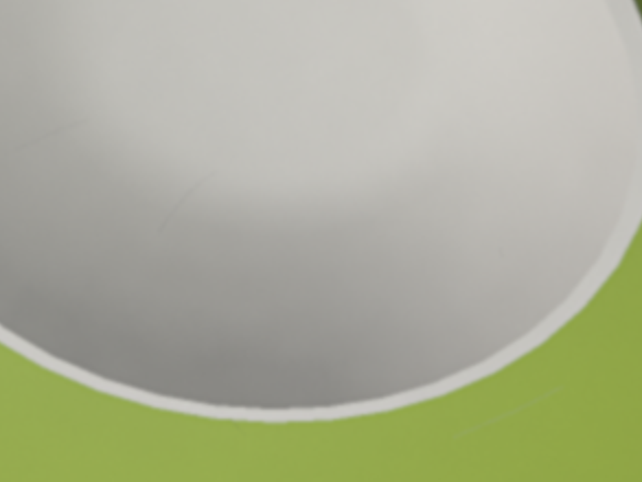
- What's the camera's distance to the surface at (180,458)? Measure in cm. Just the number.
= 26
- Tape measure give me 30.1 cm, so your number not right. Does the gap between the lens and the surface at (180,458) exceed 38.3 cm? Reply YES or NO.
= NO
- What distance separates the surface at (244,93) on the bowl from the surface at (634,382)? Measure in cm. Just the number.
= 11.5
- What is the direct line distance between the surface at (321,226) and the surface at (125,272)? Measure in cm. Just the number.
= 3.8
